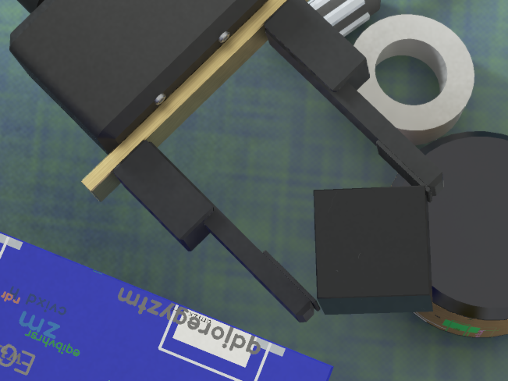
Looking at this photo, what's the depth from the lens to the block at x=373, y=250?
866 mm

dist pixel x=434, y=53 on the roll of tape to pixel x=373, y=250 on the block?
211 mm

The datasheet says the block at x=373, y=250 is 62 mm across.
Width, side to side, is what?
62 mm

